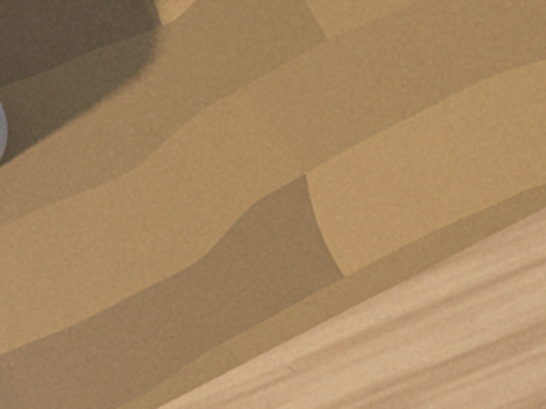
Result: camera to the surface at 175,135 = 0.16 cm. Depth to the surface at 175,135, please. I think there's been a mix-up: it looks like 0.159 m, not 0.16 cm.
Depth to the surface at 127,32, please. 0.156 m
